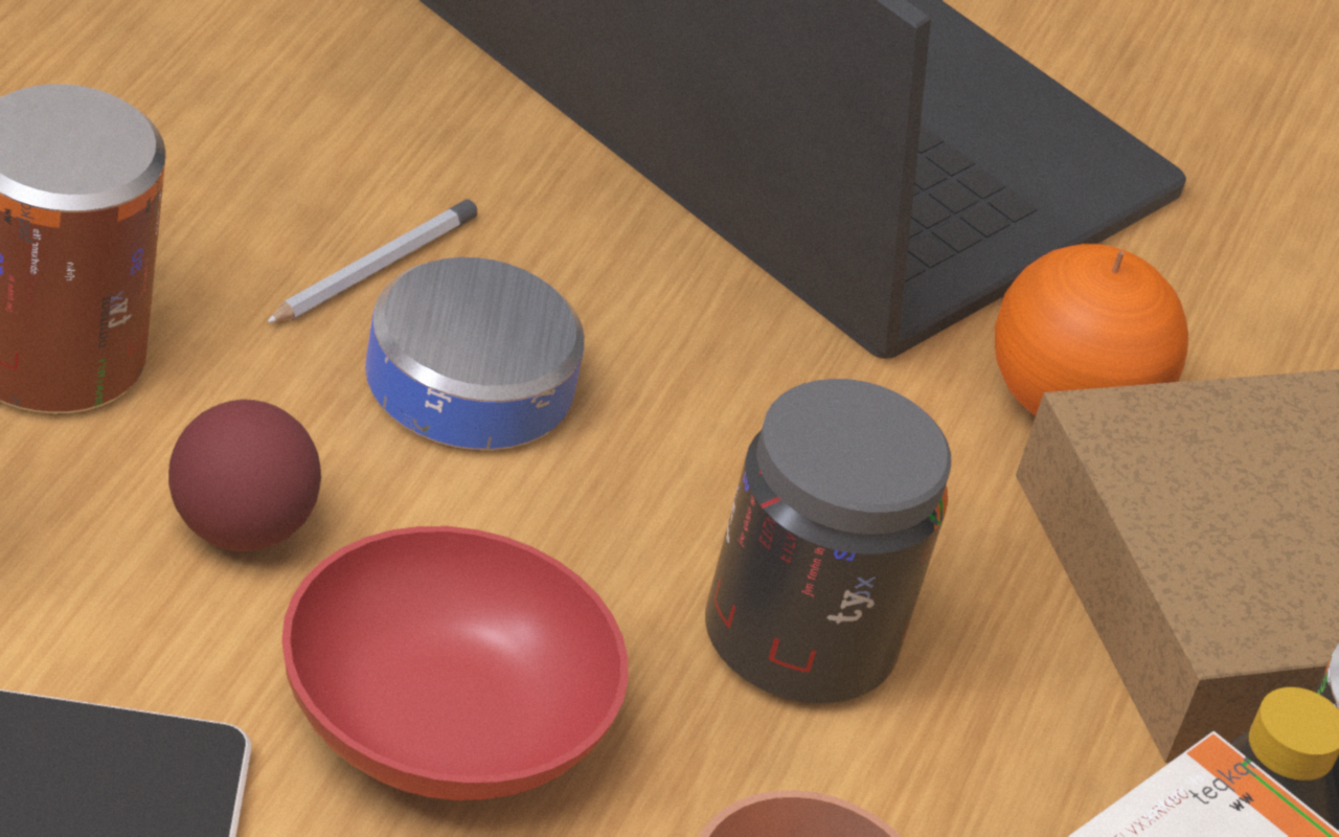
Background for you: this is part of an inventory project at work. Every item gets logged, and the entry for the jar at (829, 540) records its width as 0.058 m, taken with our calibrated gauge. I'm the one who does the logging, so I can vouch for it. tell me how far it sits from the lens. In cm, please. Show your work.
True size = 5.8 cm (from the question)
Edge pixels: (731, 512), (927, 568)
Size in pixels = √((927 - 731)² + (568 - 512)²) = 204 px
Focal length ≈ 3320 px
Distance = focal length · true size / size in pixels = 3320 · 5.8 / 204 = 94.4 cm
